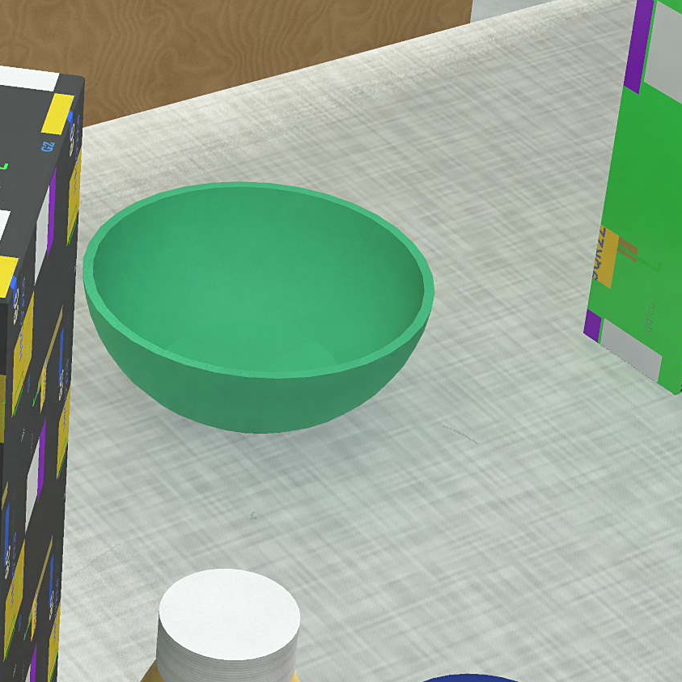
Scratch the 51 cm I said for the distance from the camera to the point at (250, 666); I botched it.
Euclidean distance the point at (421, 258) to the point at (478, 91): 17 cm.
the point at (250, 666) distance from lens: 64 cm.
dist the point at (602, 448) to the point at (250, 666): 27 cm.
